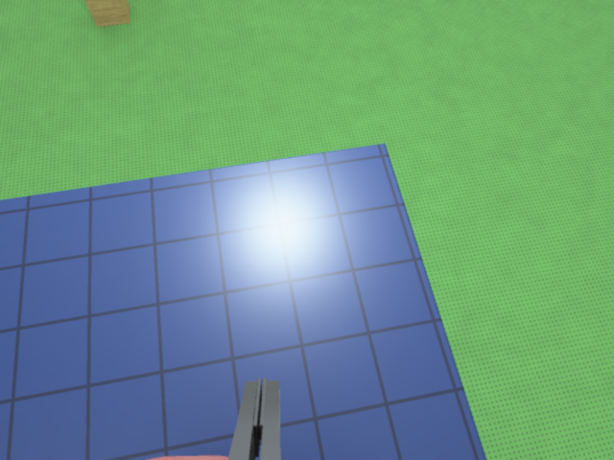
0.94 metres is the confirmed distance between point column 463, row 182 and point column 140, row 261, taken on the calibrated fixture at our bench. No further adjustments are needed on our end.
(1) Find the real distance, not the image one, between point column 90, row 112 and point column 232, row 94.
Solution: Point column 90, row 112 and point column 232, row 94 are 0.35 metres apart.
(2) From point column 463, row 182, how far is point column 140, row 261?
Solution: The direct distance between point column 463, row 182 and point column 140, row 261 works out to 0.94 metres.
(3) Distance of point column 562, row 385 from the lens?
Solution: Relative to the camera, point column 562, row 385 sits at a depth of 0.883 metres.
